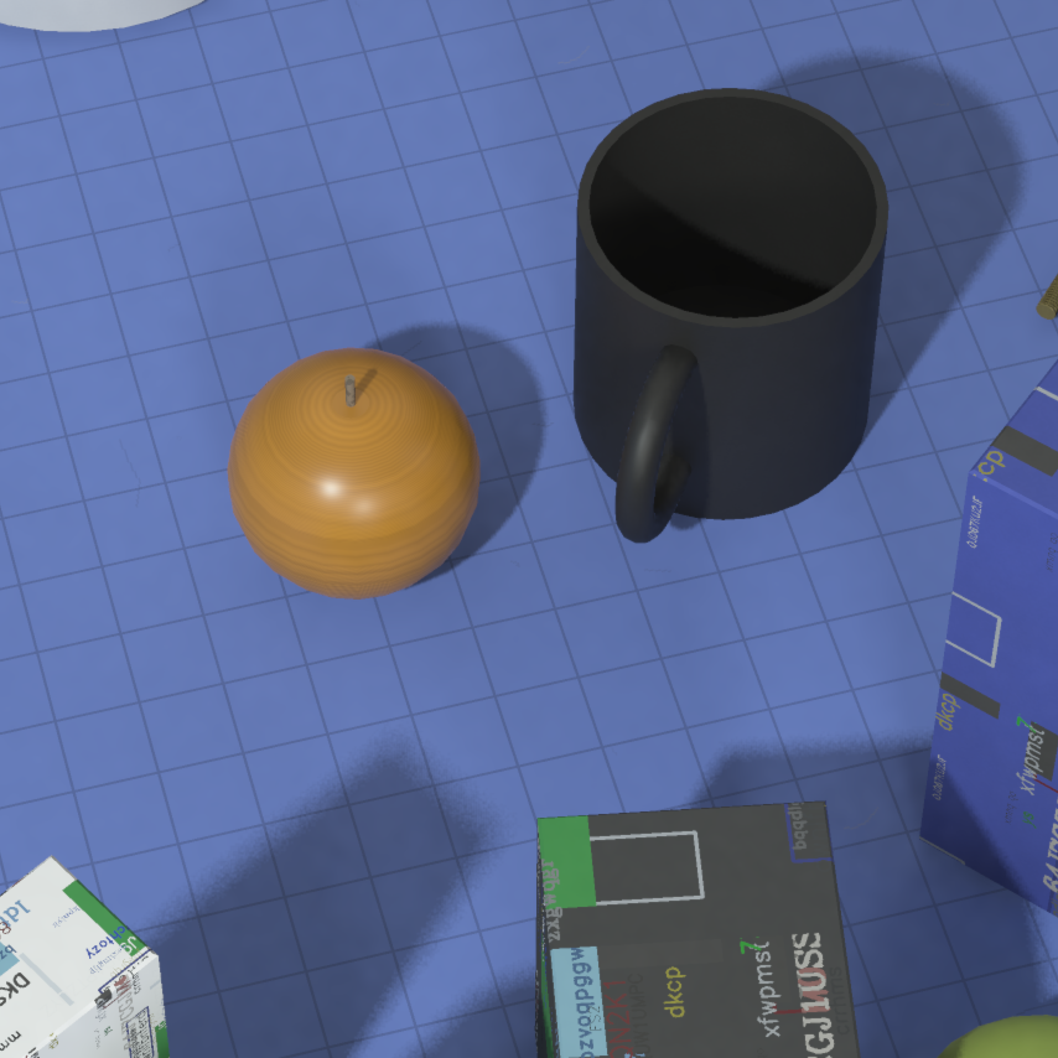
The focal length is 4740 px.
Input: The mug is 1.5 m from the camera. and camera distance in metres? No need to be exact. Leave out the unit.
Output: 1.5
